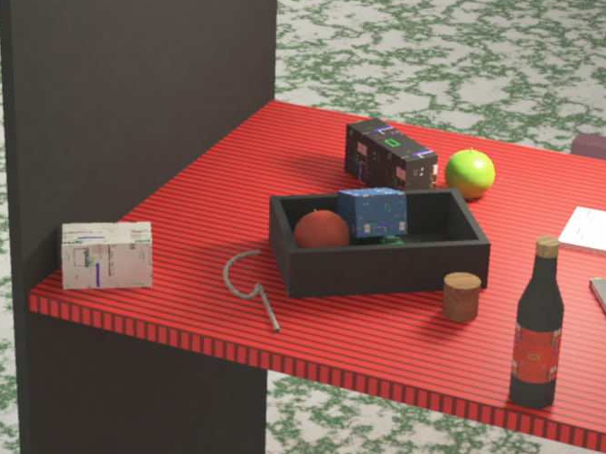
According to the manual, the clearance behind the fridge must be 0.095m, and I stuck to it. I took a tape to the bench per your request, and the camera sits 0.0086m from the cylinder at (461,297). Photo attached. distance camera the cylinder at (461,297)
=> About 2.35m, going by the photo. Is 0.0086m a typo?
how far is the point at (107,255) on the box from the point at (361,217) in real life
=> ~0.38m
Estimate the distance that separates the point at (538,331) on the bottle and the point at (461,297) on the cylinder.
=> ~0.25m
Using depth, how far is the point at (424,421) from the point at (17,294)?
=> ~1.56m
